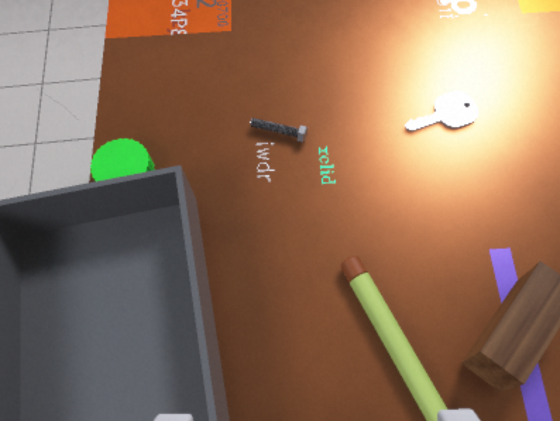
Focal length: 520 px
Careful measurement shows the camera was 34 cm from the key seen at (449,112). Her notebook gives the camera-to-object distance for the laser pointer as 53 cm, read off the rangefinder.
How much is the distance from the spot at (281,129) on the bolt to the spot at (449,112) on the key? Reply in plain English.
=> It comes to 11.2 cm.
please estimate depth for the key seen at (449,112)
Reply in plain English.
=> 34 cm, going by the figure you gave.
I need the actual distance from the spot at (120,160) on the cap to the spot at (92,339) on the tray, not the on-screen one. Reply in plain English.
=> 10.9 cm
